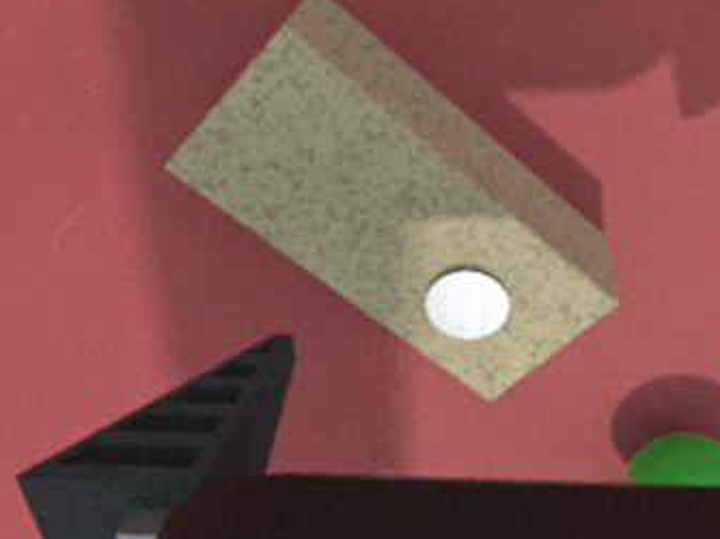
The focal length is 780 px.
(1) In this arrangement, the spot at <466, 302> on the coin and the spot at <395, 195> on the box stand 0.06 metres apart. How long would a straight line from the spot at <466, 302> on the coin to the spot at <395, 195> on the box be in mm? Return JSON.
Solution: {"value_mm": 60}
